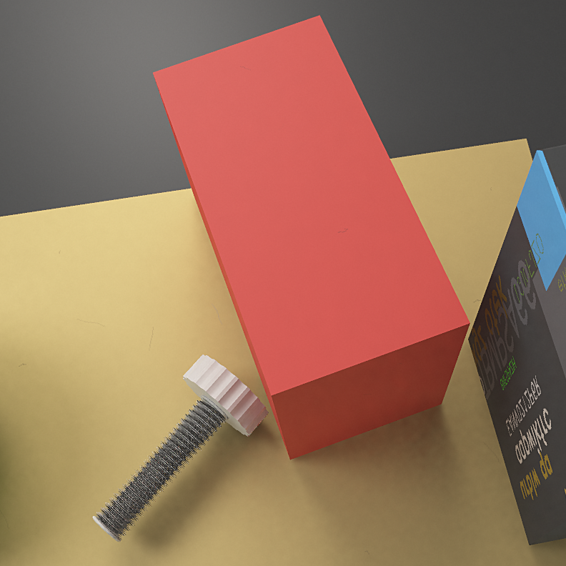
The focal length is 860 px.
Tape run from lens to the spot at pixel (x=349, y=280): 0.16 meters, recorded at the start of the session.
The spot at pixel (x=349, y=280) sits 0.16 meters from the camera.
